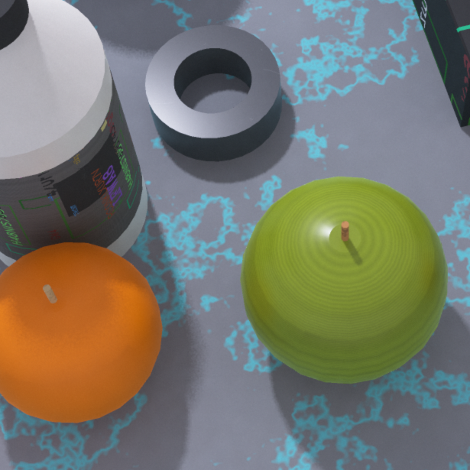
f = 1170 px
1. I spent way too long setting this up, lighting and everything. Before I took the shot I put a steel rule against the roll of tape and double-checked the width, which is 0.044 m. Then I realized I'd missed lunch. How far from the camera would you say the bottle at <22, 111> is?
0.298 m
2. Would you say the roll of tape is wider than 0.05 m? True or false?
false
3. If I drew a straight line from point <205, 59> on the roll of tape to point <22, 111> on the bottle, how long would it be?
0.112 m
